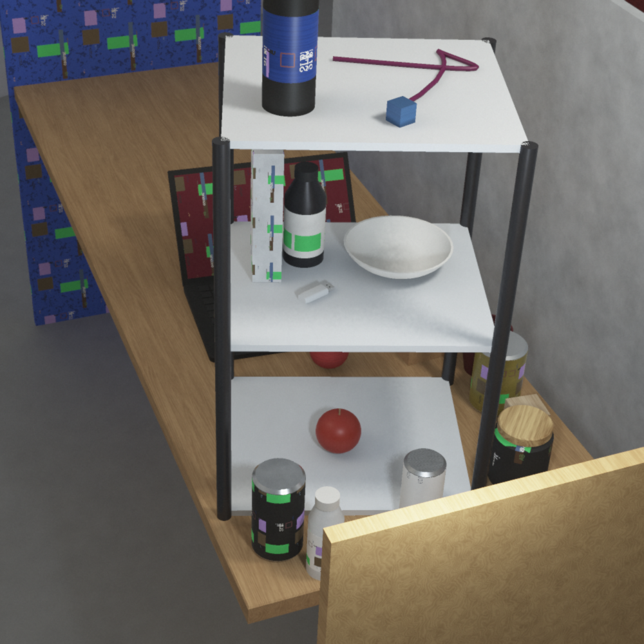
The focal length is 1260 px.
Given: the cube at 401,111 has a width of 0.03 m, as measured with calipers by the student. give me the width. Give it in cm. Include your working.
Physical size ≈ 3.0 cm, as given
No estimate is needed, so the answer is 3.0 cm.
